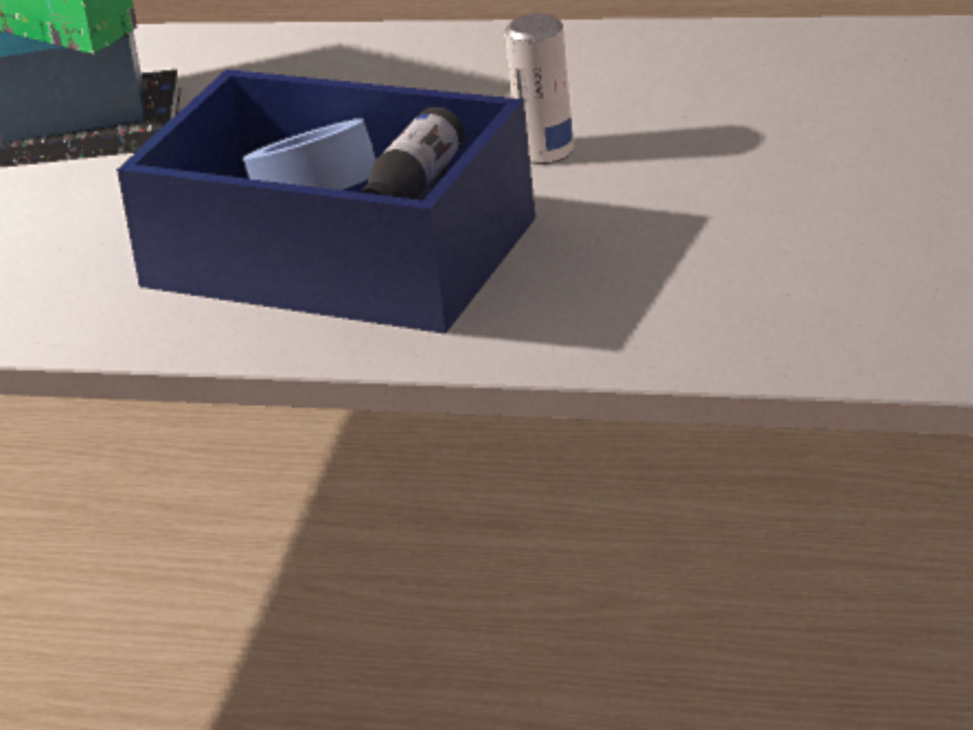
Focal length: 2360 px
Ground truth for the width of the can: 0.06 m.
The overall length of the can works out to 0.17 m.
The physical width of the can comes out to 0.06 m.
